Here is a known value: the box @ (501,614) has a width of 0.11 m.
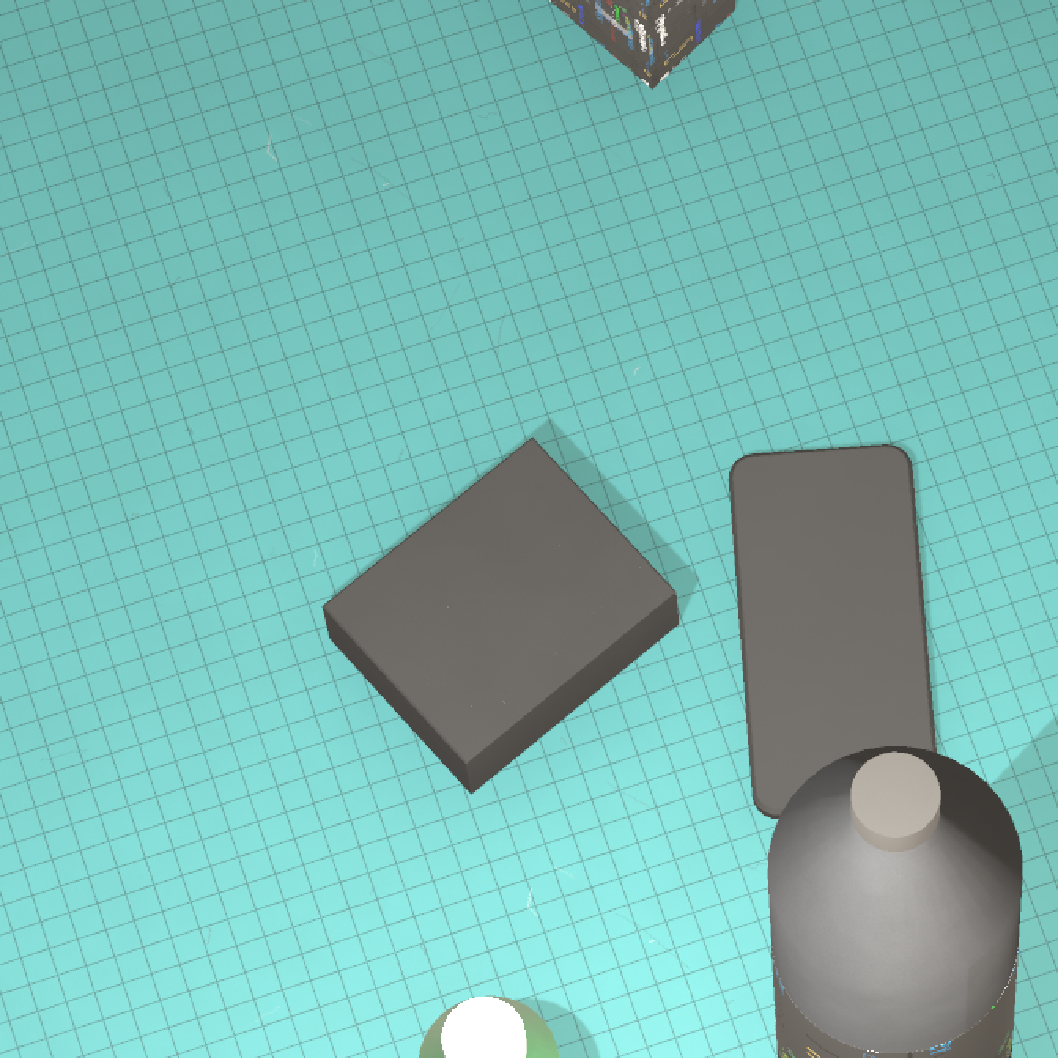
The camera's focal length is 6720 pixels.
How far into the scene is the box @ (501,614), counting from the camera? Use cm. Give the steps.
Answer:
True span = 11.0 cm (as stated)
Opposite edges: (390, 705), (612, 523)
Span in the image = √((612 - 390)² + (705 - 523)²) = 287 px
Distance = focal length · true span / span in the image = 6720 · 11.0 / 287 = 257.6 cm
